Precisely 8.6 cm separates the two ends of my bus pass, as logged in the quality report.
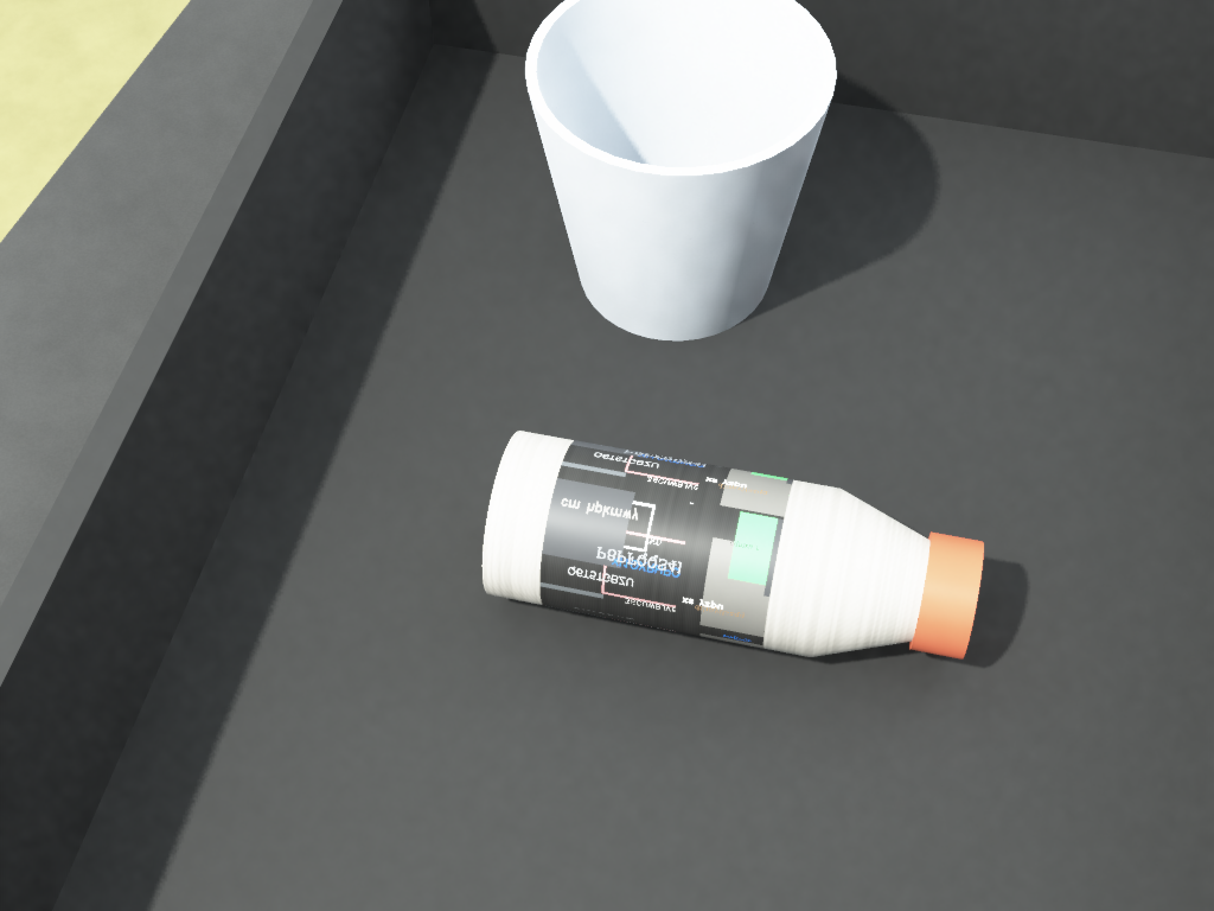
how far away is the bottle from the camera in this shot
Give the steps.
Actual span ≈ 12.2 cm
Endpoints: (488, 509), (976, 601)
Span in pixels = √((976 - 488)² + (601 - 509)²) = 497 px
Focal length ≈ 1700 px
Depth = focal length · actual span / span in pixels = 1700 · 12.2 / 497 = 41.7 cm
